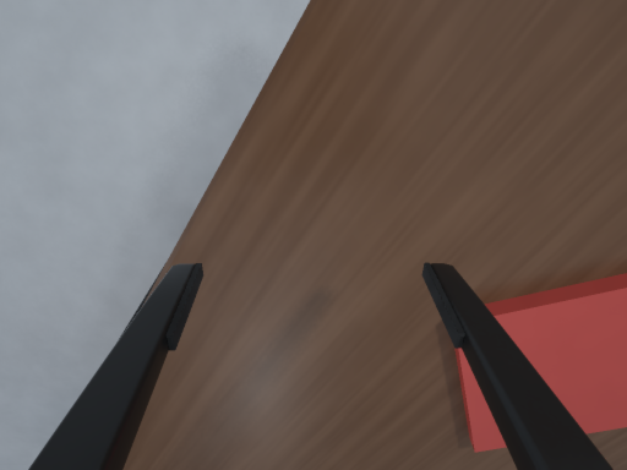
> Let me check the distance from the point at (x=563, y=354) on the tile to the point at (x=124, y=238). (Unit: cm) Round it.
around 92 cm
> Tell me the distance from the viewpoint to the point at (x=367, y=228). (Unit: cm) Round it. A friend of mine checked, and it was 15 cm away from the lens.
15 cm
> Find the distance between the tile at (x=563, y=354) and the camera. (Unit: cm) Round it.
around 17 cm
